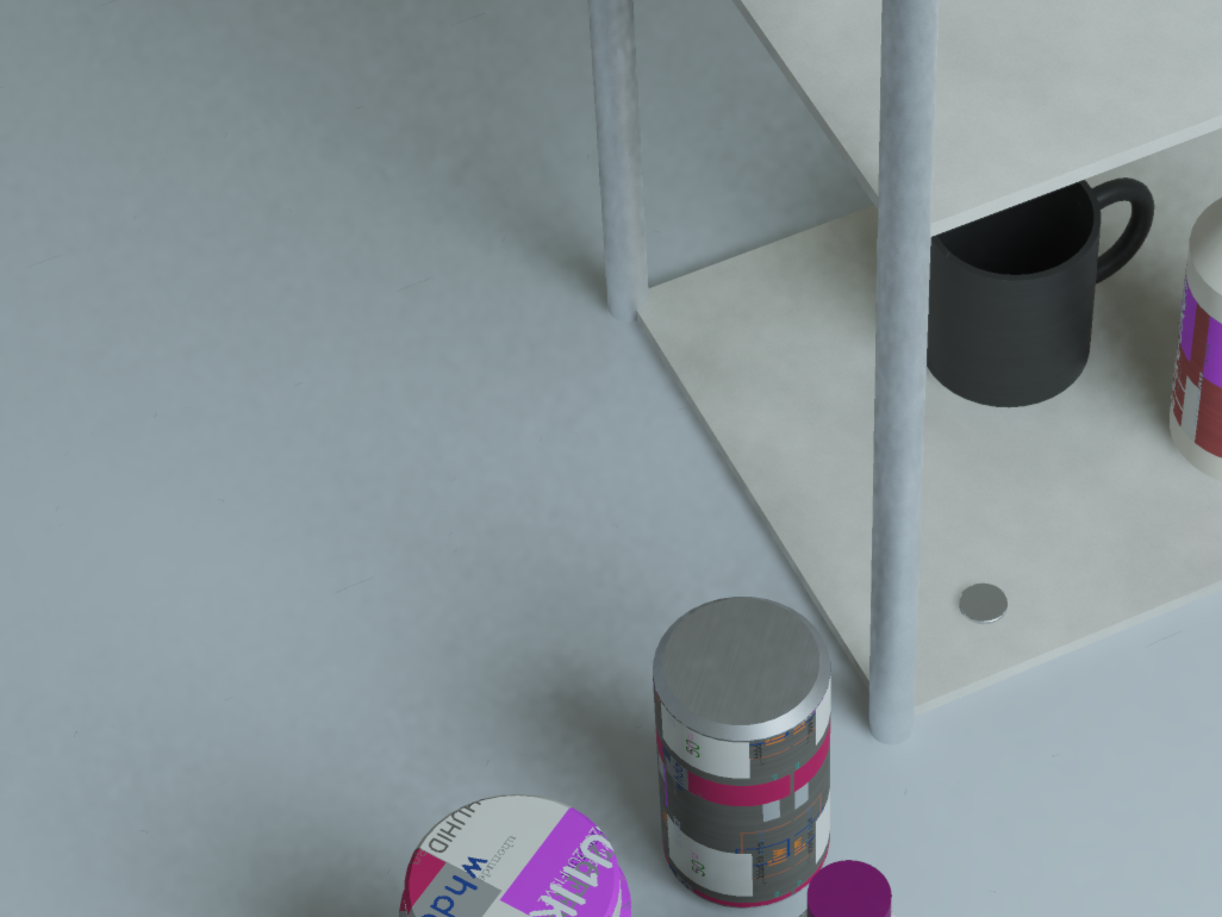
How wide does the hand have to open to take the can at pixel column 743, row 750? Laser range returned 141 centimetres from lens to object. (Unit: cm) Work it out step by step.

Distance from the camera ~ 141.0 cm, as given
Endpoints: (658, 752), (829, 752)
Apparent span = 829 - 658 = 171 px
Focal length ~ 3760 px
Real span = distance from the camera * apparent span / focal length = 141.0 * 171 / 3760 = 6.4 cm
